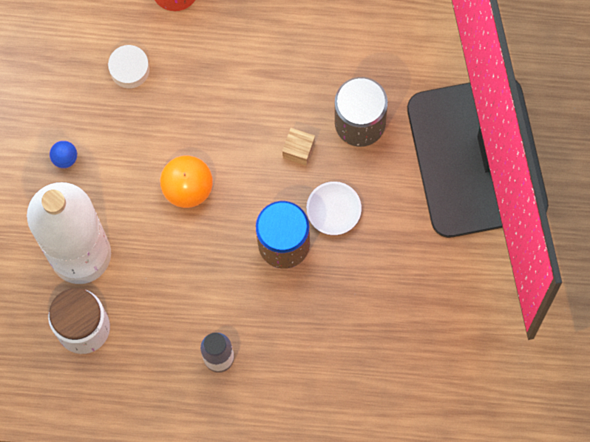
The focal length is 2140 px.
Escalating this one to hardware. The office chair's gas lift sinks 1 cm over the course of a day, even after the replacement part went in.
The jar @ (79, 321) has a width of 7 cm.
